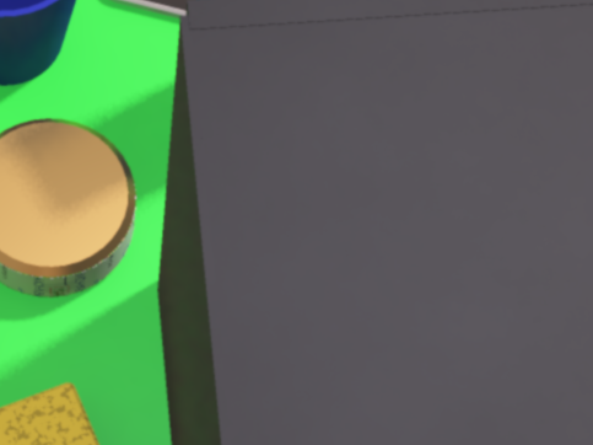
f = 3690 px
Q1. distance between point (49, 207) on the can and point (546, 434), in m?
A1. around 0.41 m

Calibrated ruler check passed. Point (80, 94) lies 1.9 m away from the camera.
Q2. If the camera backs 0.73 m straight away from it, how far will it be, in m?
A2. 2.63 m

